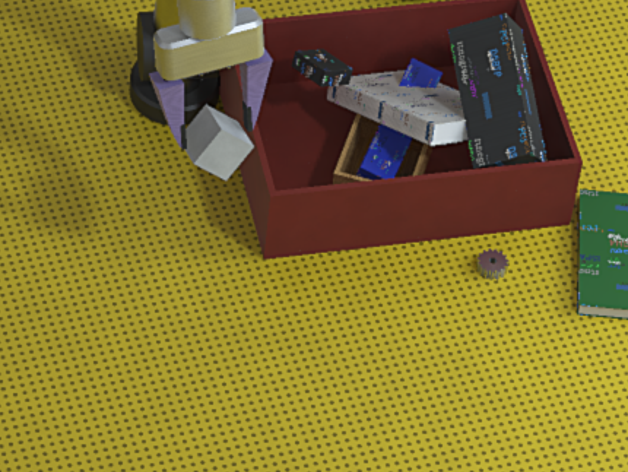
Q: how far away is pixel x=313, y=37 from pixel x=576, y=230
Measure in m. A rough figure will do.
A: Around 0.4 m, point to point.
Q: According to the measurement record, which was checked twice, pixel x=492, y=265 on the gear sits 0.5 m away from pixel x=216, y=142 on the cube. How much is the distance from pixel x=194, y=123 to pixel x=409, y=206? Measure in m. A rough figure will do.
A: Straight line: 0.4 m.
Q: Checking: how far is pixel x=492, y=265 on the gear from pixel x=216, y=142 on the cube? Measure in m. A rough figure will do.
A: No need to estimate: it's 0.5 m.
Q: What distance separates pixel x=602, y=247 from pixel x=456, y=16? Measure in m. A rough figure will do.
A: It comes to 0.4 m.
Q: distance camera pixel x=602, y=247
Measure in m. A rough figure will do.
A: 4.5 m.
